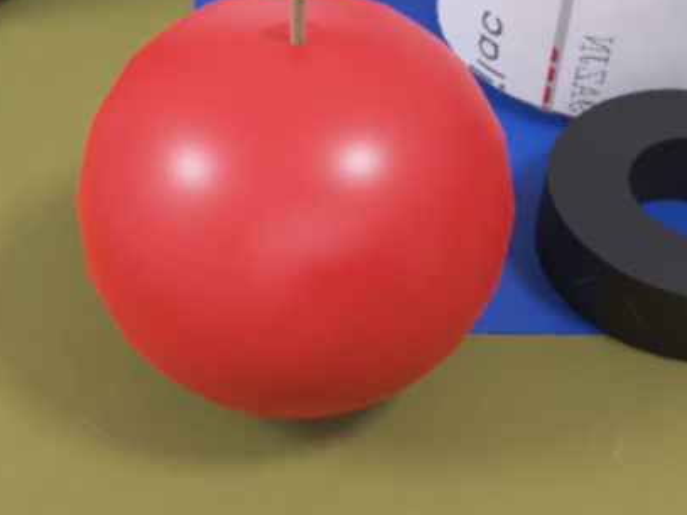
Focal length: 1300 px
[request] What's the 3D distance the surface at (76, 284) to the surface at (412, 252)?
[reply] I get 97mm.
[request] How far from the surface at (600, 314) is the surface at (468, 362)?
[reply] Looks like 30mm.
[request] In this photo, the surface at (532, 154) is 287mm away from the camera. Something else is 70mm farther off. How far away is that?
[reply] It works out to 357mm.
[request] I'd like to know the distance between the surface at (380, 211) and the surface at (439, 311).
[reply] I get 21mm.
